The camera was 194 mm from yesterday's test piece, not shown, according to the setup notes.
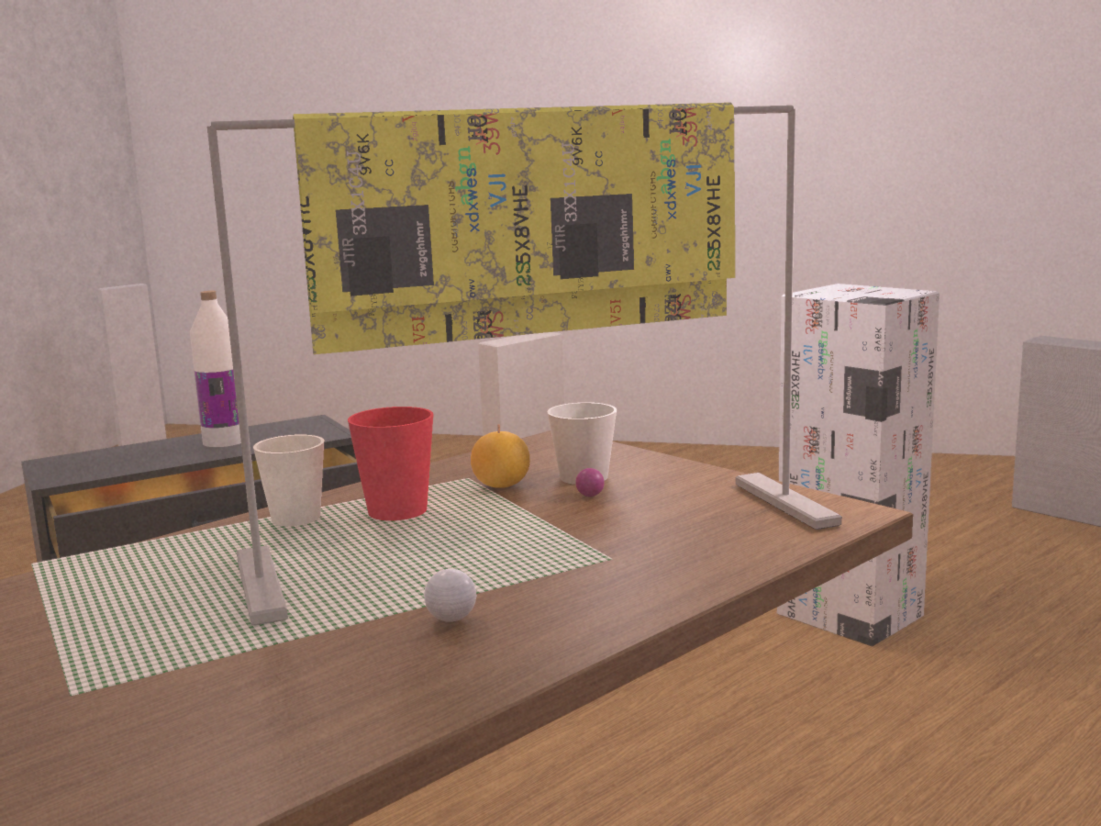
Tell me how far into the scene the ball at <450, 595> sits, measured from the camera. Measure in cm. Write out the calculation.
True size ≈ 4.1 cm
Opposite edges: (424, 595), (475, 595)
Size in pixels = 475 − 424 = 51 px
Focal length ≈ 1090 px
Distance = focal length × true size ÷ size in pixels = 1090 × 4.1 ÷ 51 = 87.6 cm
